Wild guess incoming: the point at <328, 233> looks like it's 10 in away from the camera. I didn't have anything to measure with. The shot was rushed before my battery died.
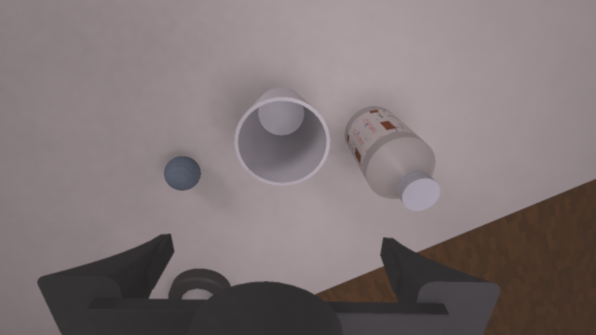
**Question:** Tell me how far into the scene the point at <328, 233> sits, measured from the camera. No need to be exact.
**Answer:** about 17 in

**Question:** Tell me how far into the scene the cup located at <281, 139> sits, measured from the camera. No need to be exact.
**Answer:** about 13 in

